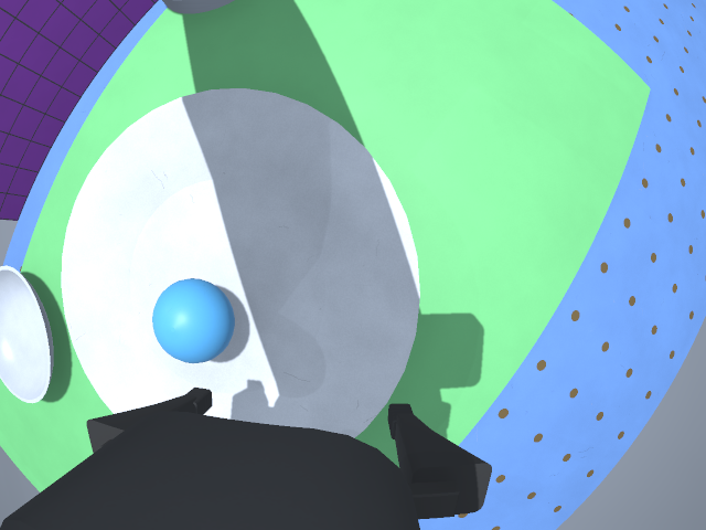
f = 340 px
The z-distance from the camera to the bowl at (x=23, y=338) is 7.3 inches.
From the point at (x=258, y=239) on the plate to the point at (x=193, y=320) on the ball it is 2.3 inches.
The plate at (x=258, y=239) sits 7 inches from the camera.
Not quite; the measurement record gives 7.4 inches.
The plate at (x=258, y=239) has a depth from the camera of 7.4 inches.
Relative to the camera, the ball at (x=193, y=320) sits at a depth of 5.8 inches.
